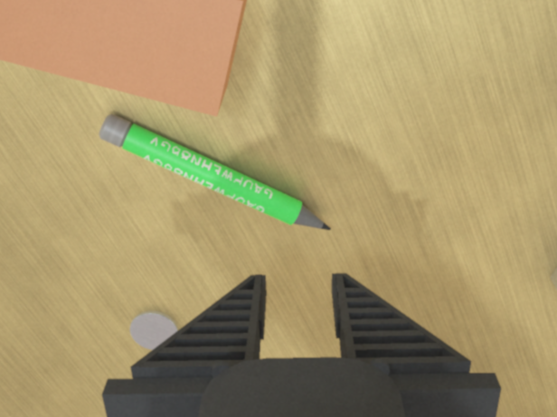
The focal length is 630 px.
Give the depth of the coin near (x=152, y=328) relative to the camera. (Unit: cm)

~26.1 cm

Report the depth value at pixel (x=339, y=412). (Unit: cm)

~12.1 cm

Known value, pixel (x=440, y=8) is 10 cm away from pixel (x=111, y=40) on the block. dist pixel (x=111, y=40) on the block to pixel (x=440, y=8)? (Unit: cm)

10 cm

